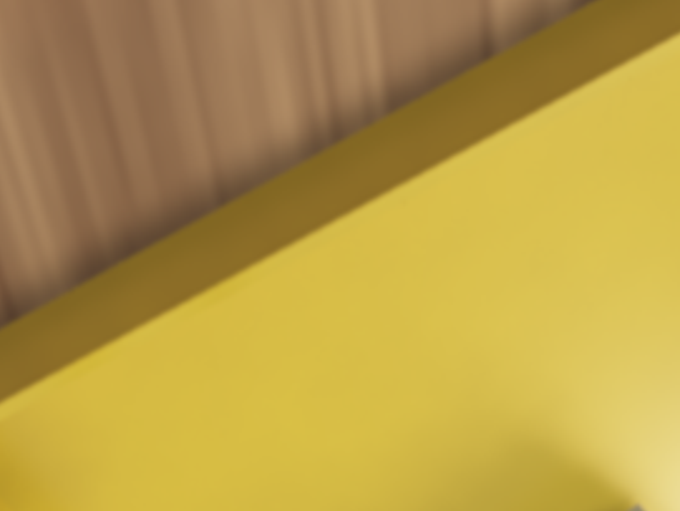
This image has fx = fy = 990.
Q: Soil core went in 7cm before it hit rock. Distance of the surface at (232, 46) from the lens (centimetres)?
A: 15.6cm
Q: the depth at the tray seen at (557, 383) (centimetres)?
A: 19.8cm
